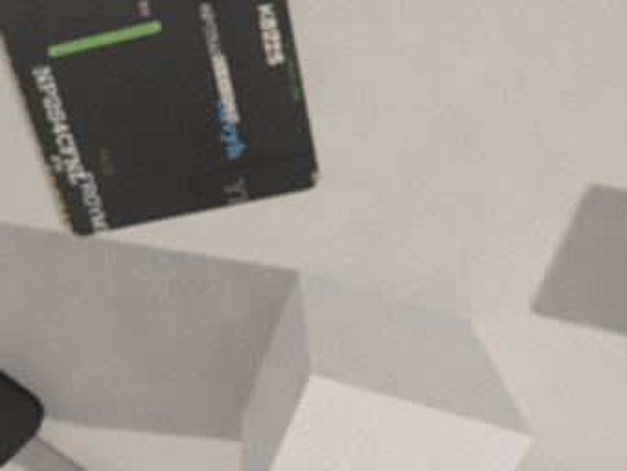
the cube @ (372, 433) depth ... 0.121m.
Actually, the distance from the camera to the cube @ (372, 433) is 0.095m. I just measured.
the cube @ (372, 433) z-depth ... 0.095m.
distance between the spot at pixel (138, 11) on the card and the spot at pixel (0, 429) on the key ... 0.08m.
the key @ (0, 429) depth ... 0.125m.
